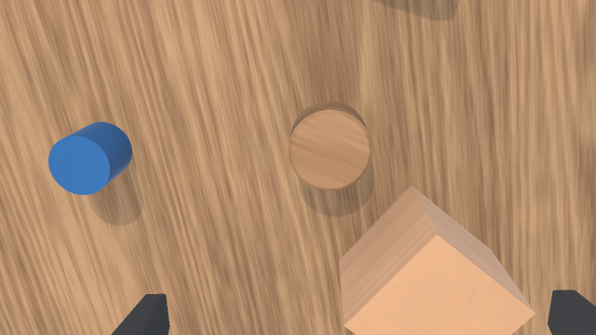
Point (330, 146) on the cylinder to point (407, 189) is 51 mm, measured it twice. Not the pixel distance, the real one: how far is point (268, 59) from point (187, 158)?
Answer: 60 mm
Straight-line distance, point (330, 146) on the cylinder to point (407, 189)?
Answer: 51 mm
